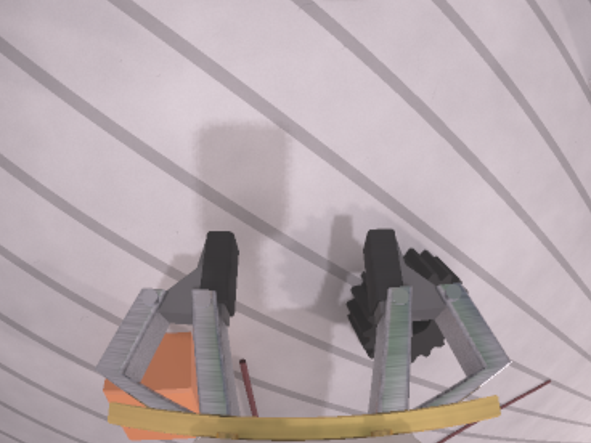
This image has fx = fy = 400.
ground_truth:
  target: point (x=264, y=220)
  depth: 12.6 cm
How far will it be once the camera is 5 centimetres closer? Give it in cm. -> 7.6
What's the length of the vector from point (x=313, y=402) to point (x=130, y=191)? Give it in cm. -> 12.5
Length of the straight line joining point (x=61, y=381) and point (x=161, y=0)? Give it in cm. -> 15.4
